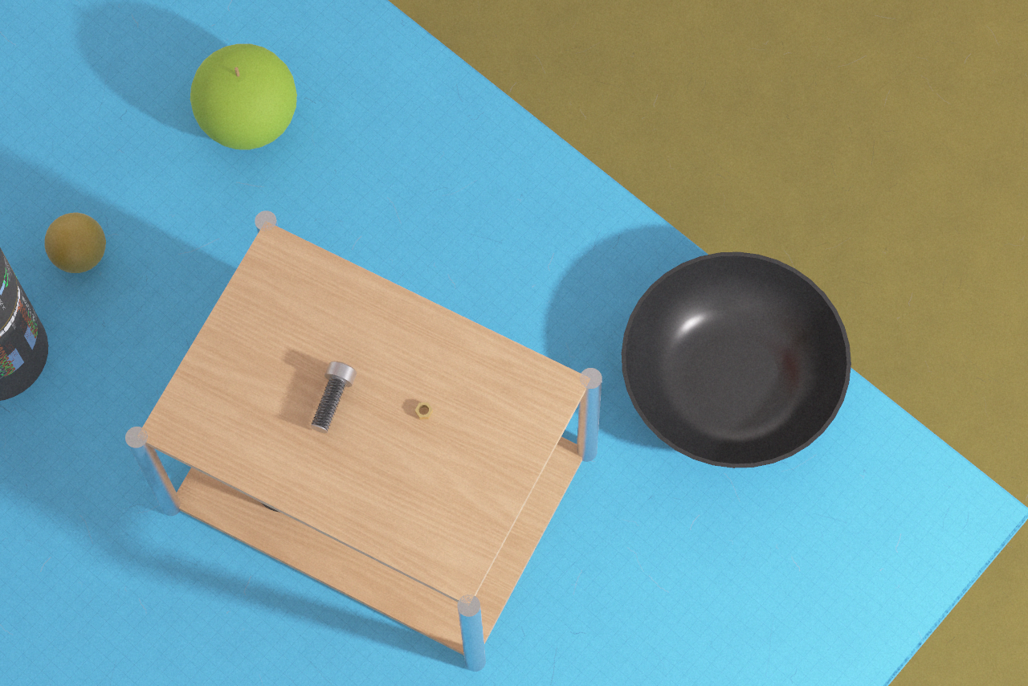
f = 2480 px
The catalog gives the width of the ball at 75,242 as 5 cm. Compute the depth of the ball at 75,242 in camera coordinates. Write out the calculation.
True size ≈ 5.0 cm, as given
Edges: (44, 242), (105, 242)
Apparent size = 105 - 44 = 61 px
Distance = focal length * true size / apparent size = 2480 * 5.0 / 61 = 203.3 cm
